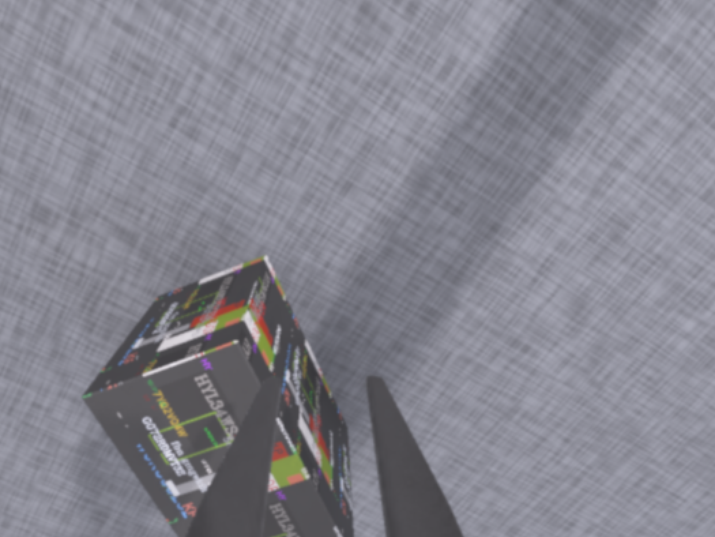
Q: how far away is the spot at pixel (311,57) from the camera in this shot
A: around 23.5 cm
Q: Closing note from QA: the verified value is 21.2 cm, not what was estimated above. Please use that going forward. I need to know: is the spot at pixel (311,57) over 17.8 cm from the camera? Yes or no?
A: yes
